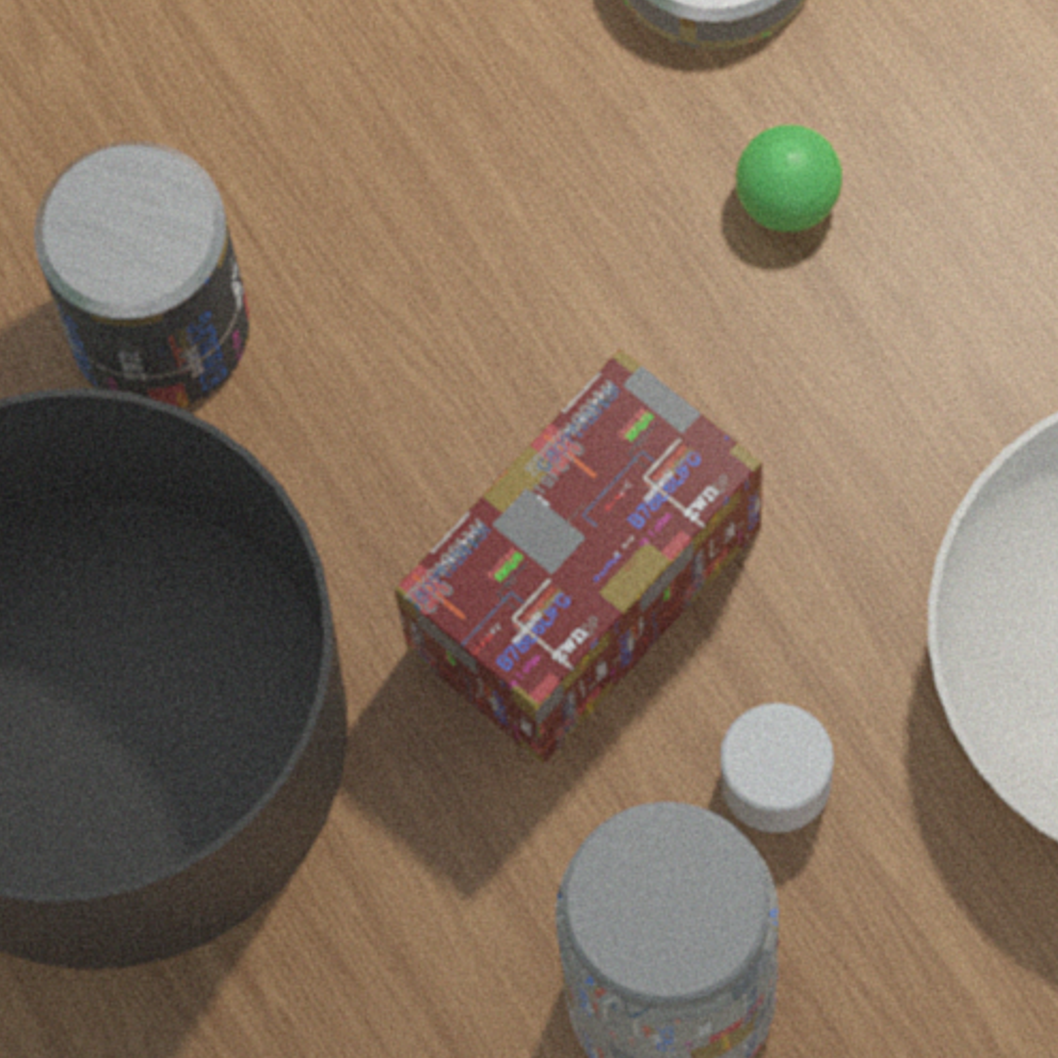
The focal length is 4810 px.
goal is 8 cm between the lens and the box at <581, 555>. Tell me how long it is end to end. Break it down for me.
Depth: about 184.1 cm
Endpoints: (457, 689), (705, 419)
Apparent size = sqrt((705 - 457)^2 + (689 - 419)^2) = 367 px
Physical size = depth * apparent size / focal length = 184.1 * 367 / 4810 = 14.0 cm
